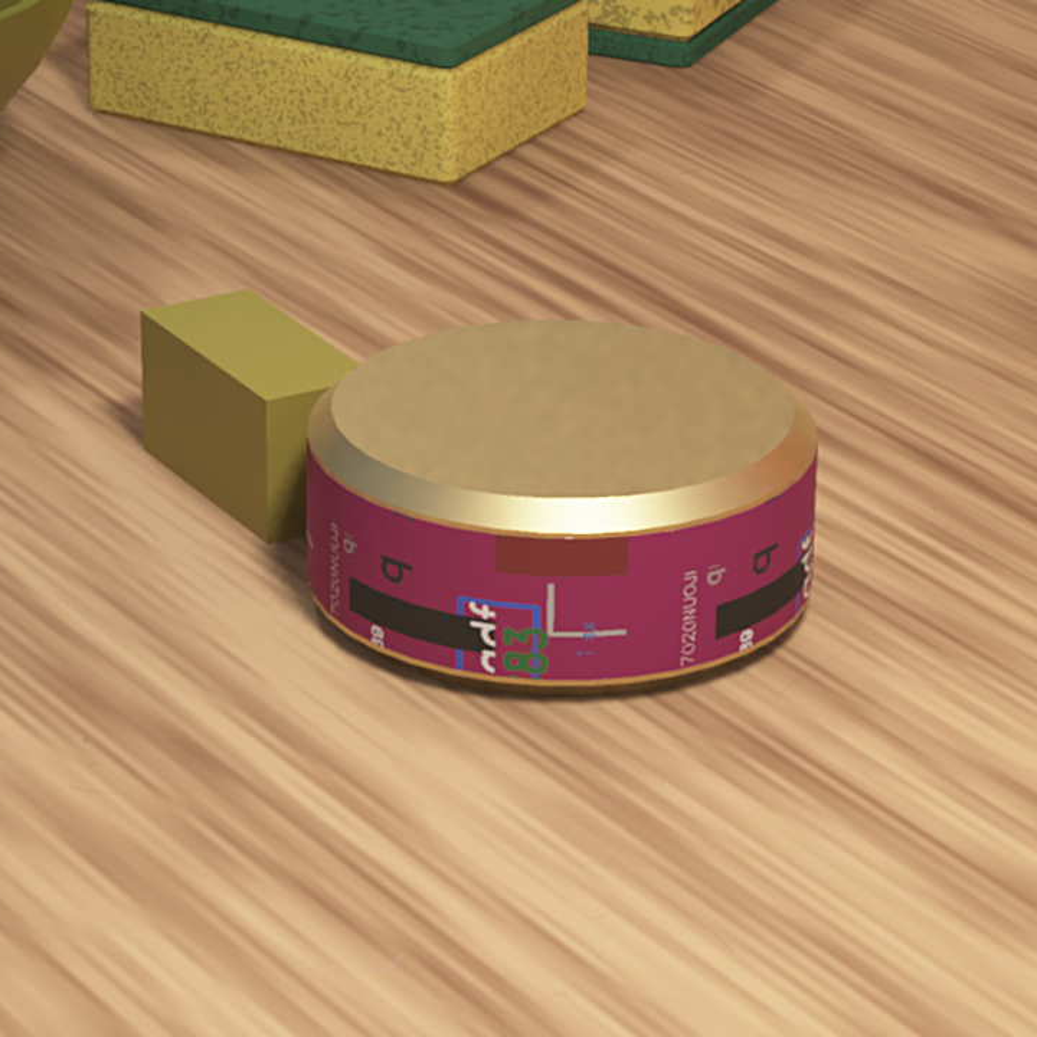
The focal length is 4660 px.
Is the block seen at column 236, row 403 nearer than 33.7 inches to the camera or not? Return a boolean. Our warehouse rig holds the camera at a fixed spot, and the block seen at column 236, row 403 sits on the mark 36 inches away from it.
false
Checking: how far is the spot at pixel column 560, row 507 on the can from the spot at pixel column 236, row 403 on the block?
approximately 4 inches
